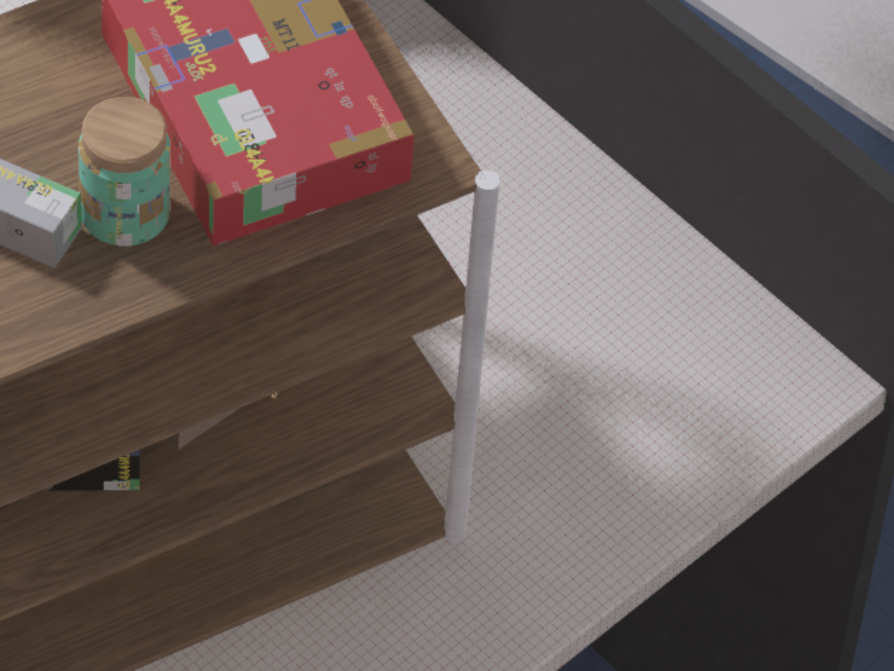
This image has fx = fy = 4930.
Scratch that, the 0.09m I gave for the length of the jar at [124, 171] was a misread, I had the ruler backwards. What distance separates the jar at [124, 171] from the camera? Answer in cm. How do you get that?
Real size ≈ 10.8 cm
Edges: (124, 97), (124, 245)
Size in the image = 245 − 97 = 148 px
Distance from the camera = focal length × real size ÷ size in the image = 4930 × 10.8 ÷ 148 = 359.8 cm
